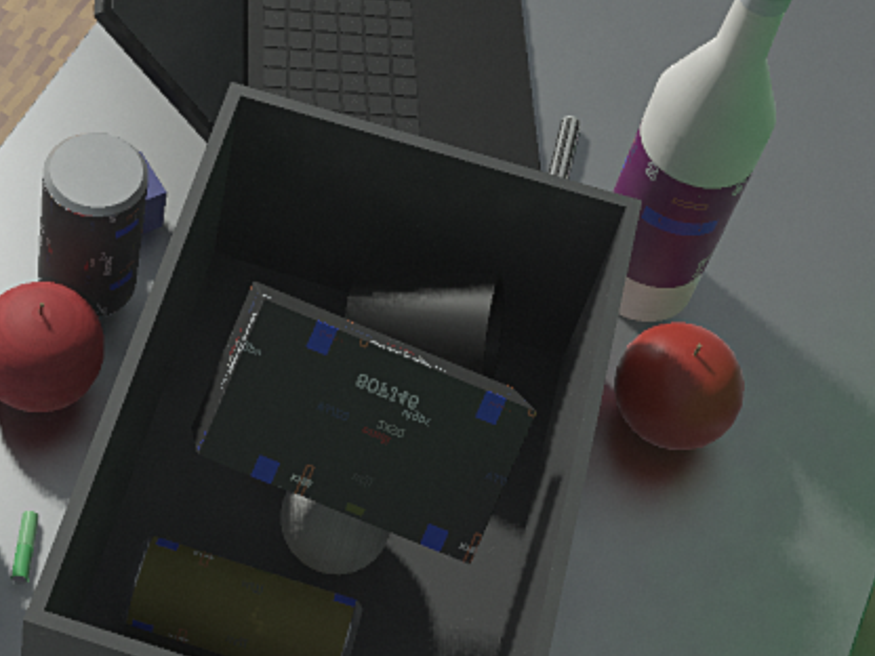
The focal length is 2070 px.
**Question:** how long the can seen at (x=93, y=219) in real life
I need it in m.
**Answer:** 0.11

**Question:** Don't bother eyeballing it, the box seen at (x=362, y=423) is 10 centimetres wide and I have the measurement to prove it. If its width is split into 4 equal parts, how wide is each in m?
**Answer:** 0.025

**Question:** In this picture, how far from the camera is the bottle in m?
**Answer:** 1.26

